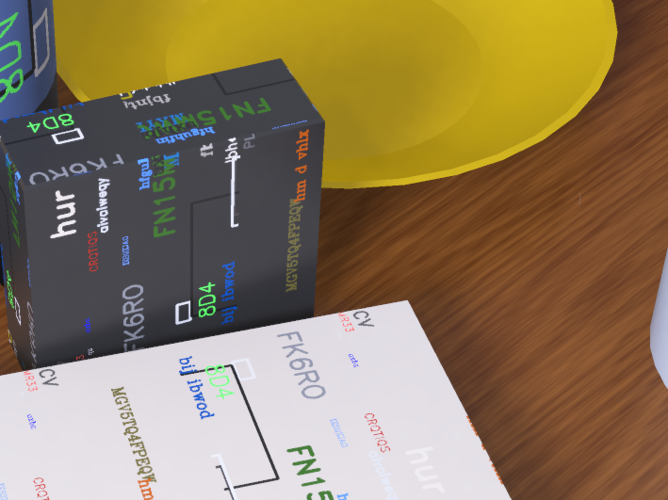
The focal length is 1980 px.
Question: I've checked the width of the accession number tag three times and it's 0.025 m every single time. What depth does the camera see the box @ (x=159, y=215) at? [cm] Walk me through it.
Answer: Real span ≈ 8.6 cm
Edge pixels: (0, 242), (320, 183)
Span in pixels = √((320 − 0)² + (242 − 183)²) = 325 px
Distance = focal length × real span / span in pixels = 1980 × 8.6 / 325 = 52.4 cm
